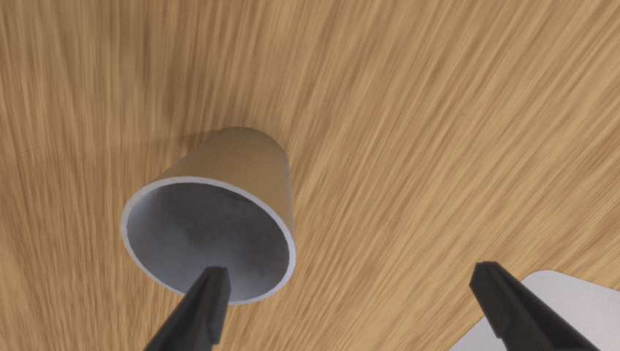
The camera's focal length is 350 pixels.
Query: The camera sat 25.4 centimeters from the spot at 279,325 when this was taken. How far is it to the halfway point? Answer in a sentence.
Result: It works out to 12.7 centimeters.
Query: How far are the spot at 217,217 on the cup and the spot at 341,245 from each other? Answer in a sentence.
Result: The straight-line distance between the spot at 217,217 on the cup and the spot at 341,245 is 7.4 centimeters.
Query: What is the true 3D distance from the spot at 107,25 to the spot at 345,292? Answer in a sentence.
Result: The segment joining the spot at 107,25 and the spot at 345,292 has a length of 19.6 centimeters.
